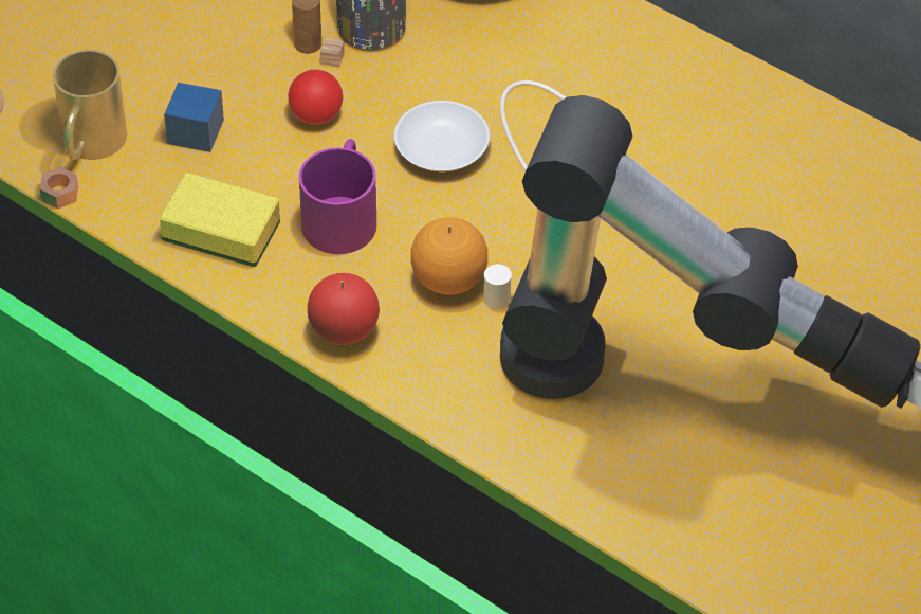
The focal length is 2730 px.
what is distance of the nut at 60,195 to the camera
It's roughly 2.99 m from the lens.

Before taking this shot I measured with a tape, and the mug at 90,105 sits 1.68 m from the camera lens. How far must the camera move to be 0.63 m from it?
It works out to 1.05 m.

